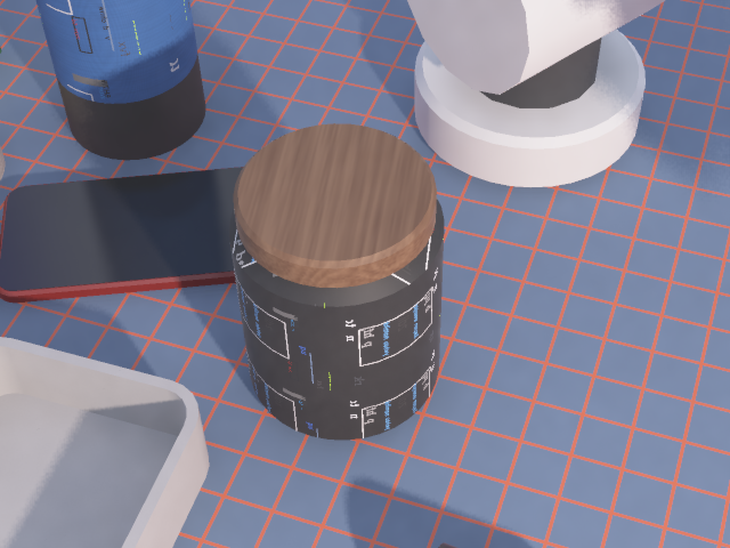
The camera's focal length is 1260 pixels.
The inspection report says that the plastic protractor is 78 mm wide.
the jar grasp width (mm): 84
